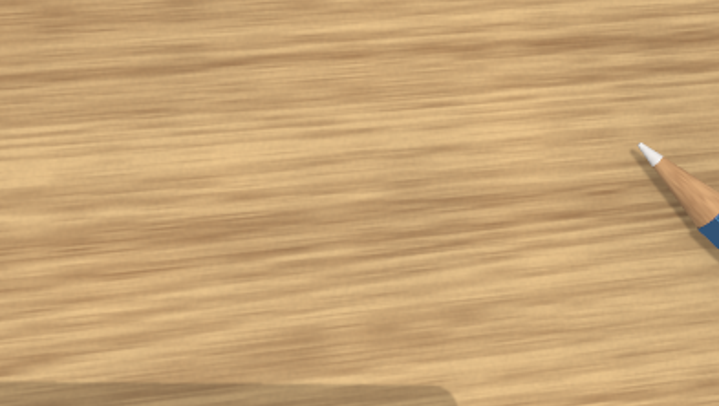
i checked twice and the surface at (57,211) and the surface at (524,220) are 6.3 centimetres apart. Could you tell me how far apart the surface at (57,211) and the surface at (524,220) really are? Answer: 6.3 centimetres
